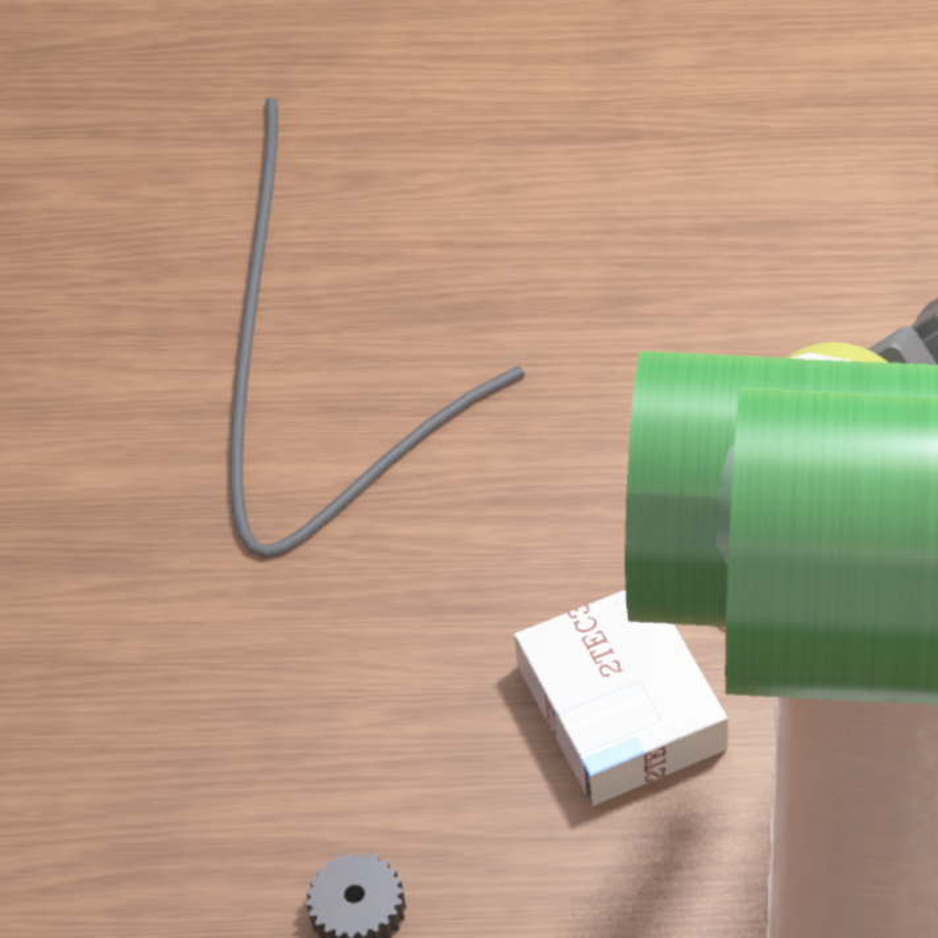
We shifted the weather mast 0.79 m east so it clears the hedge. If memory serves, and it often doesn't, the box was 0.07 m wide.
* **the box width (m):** 0.08
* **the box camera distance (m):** 1.34
